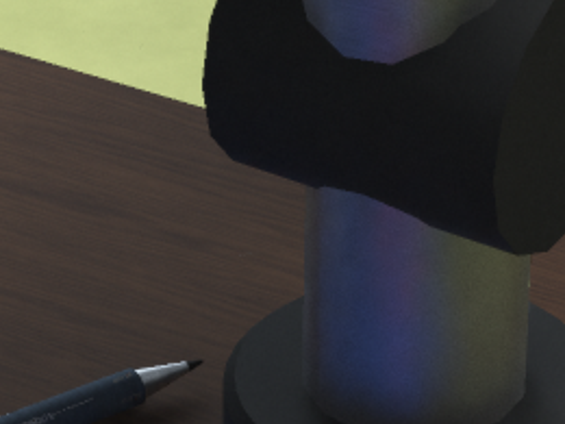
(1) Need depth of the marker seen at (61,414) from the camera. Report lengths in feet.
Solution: about 5 ft
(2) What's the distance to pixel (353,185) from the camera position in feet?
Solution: about 5 ft
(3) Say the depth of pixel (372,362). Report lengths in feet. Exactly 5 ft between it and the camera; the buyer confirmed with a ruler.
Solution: 5 ft
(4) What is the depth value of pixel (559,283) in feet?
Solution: about 6 ft
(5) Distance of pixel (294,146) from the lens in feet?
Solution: about 5 ft
